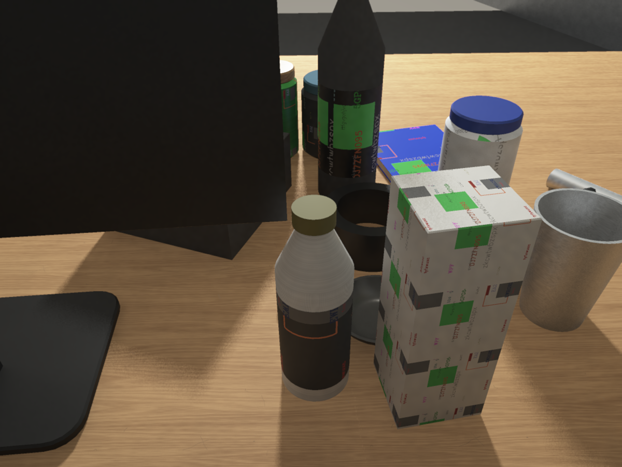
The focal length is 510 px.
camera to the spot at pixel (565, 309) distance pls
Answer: That's 45cm.
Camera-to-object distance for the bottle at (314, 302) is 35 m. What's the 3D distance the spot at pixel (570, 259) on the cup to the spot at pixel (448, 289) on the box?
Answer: ~17cm
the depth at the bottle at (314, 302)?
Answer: 35 m can't be right. It looks like about 35cm.
